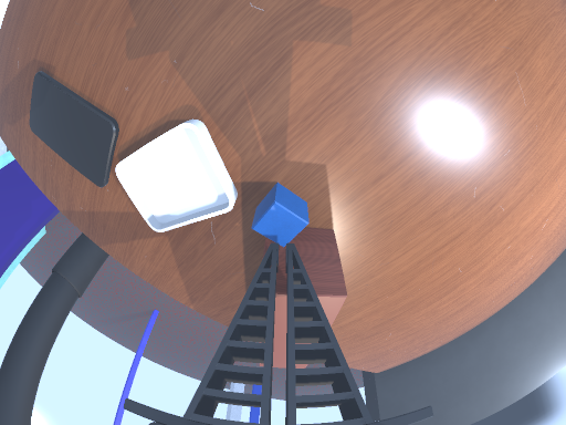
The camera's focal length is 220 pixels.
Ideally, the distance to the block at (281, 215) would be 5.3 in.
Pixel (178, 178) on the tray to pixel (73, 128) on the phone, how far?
Roughly 5.1 in

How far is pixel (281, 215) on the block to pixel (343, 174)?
Roughly 2.3 in

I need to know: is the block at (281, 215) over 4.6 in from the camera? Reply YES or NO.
YES

